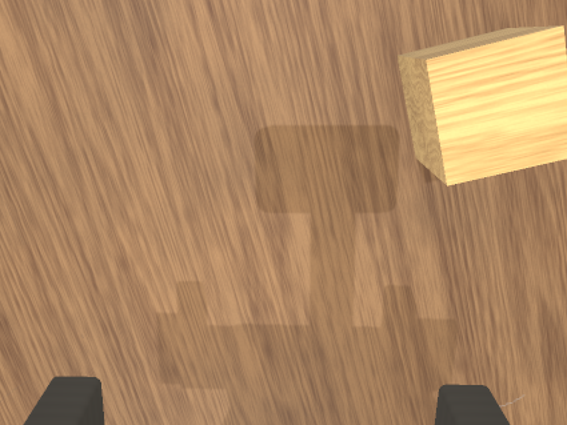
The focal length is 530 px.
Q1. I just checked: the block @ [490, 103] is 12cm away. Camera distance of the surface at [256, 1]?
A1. Depth: 14cm.

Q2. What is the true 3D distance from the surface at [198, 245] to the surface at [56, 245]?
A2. 4cm

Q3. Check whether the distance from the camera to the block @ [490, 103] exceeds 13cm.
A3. no

